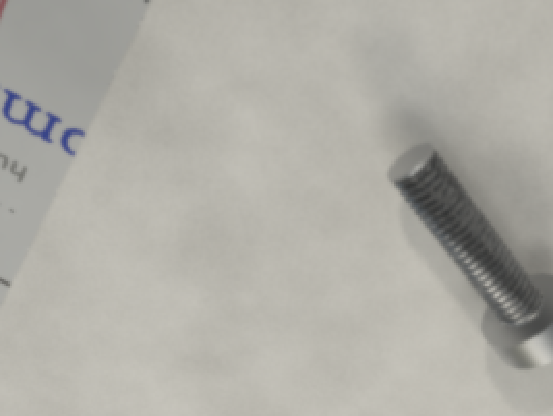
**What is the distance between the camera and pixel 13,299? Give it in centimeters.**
20

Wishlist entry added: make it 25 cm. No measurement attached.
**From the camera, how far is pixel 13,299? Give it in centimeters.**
20

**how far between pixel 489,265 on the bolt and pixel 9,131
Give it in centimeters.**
11.2

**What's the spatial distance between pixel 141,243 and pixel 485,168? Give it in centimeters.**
8.6

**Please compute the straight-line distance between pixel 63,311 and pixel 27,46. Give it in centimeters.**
7.2

